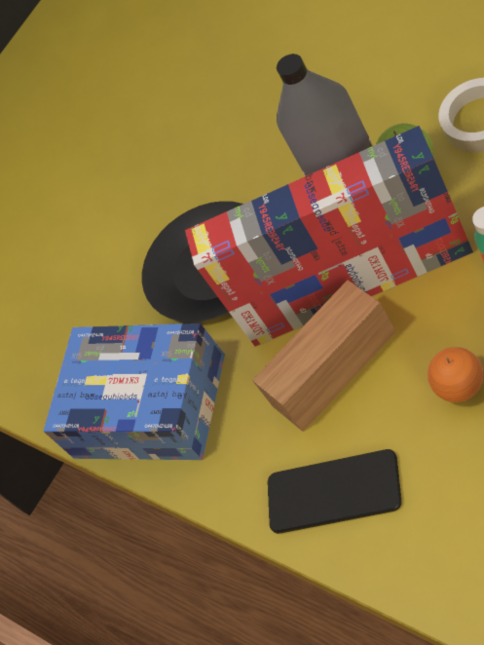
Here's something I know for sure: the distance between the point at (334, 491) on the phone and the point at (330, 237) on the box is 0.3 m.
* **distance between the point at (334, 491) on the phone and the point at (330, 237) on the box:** 0.3 m
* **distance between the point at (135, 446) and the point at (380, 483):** 0.3 m
